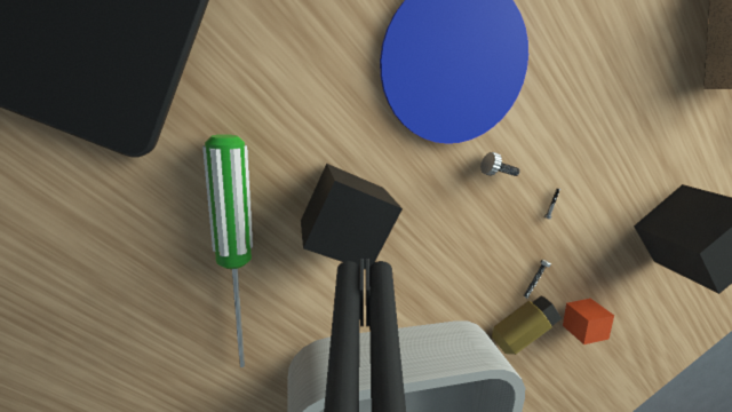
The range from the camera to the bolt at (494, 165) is 0.211 meters.
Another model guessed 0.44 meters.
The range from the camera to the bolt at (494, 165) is 0.211 meters.
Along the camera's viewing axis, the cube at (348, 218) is 0.176 meters out.
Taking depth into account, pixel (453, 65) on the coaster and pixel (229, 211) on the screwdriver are 0.146 meters apart.
